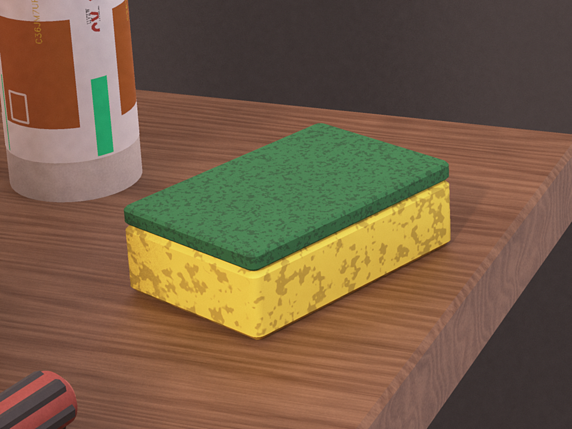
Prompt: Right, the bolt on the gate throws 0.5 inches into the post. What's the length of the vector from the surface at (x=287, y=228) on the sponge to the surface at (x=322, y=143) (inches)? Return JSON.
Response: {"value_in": 2.7}

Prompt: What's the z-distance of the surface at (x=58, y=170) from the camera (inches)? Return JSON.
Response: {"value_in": 29.7}

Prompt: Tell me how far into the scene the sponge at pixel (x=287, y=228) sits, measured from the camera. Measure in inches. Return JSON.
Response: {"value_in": 25.8}

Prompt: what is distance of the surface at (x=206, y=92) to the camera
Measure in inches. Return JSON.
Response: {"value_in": 45.2}

